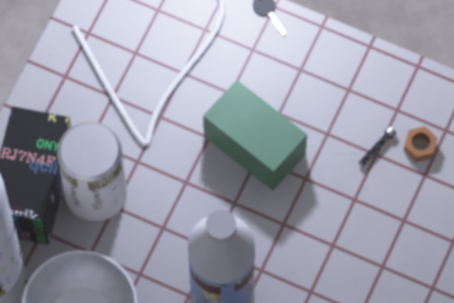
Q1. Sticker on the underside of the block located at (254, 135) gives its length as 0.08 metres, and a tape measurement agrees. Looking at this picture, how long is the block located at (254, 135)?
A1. 0.08 metres

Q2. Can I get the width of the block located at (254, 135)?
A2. 0.05 metres

